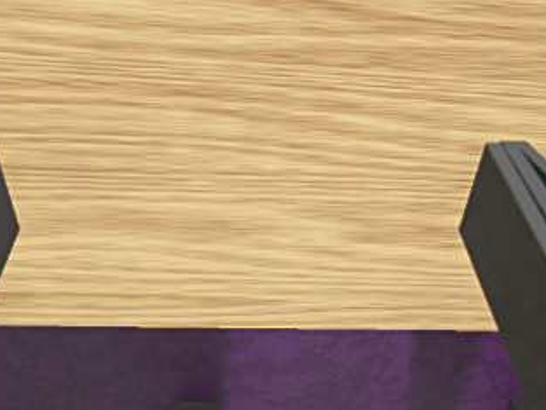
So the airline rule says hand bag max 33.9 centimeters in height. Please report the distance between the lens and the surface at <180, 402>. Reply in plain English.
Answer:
The camera is separated from the surface at <180, 402> by 168.8 centimeters.
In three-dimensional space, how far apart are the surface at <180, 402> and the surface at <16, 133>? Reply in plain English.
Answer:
Going straight from the surface at <180, 402> to the surface at <16, 133> covers 159.4 centimeters.
